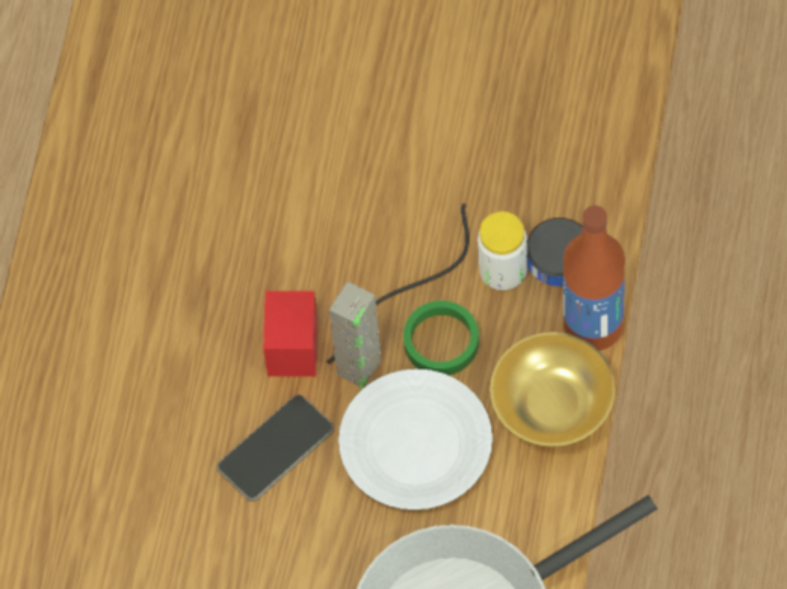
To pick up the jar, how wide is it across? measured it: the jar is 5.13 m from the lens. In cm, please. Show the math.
Depth ≈ 513.0 cm (as stated)
Edges: (480, 251), (527, 249)
Apparent span = √((527 − 480)² + (251 − 249)²) = 47 px
Focal length ≈ 4100 px
Real span = depth × apparent span / focal length = 513.0 × 47 / 4100 = 5.9 cm
